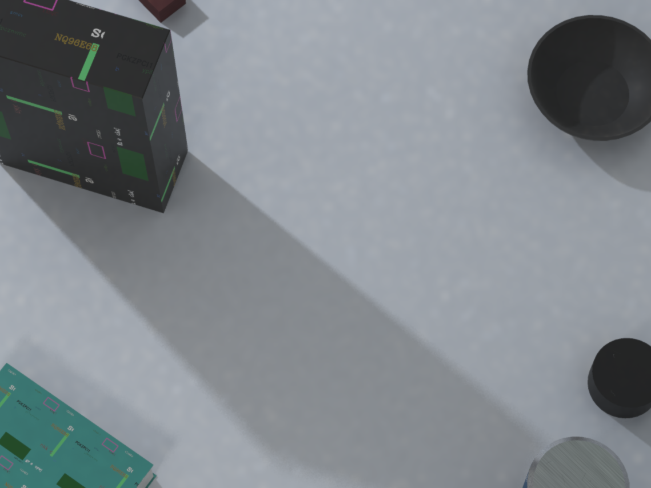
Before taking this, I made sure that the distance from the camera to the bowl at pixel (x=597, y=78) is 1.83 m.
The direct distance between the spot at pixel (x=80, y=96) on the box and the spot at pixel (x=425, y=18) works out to 0.41 m.
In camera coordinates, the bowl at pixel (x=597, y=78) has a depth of 1.83 m.
